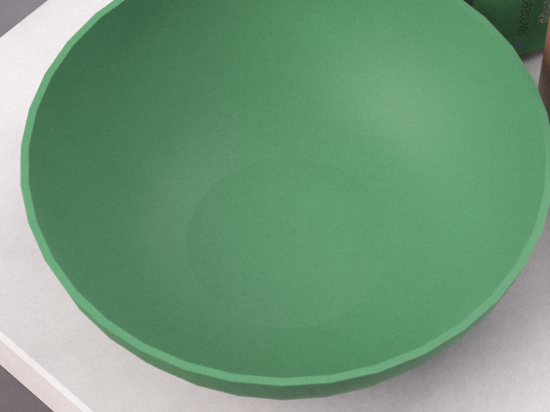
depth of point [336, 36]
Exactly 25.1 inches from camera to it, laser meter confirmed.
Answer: 25.1 inches
